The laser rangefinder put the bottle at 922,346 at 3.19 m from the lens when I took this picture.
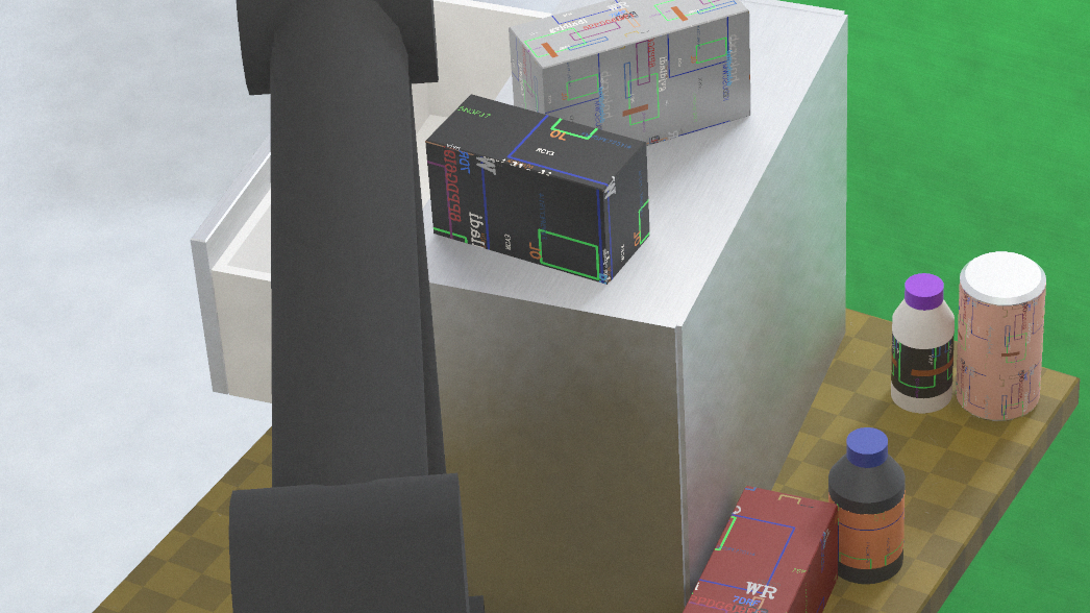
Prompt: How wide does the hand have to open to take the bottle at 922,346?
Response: about 0.06 m

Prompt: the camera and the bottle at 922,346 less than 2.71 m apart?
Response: no

